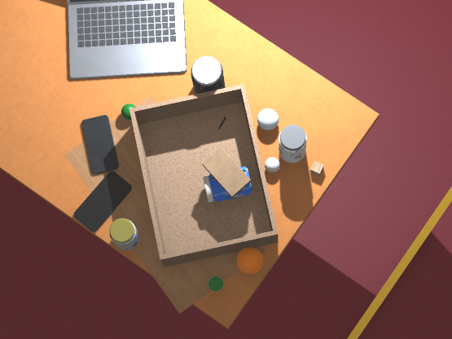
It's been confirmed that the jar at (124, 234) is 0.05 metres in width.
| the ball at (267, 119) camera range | 2.4 metres. |
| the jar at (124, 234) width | 0.05 metres. |
